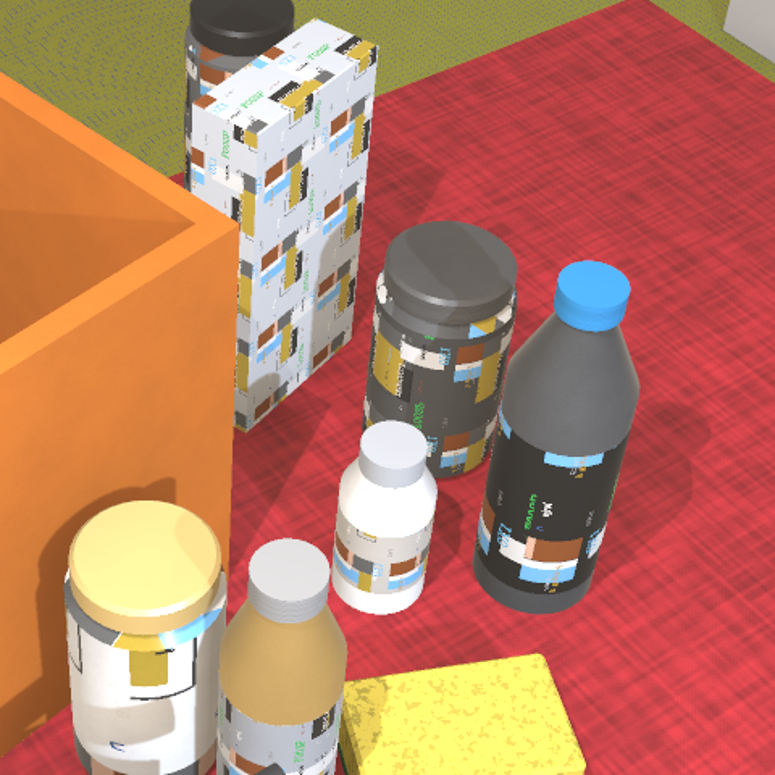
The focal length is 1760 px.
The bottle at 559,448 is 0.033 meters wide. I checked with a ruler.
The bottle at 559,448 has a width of 0.033 meters.
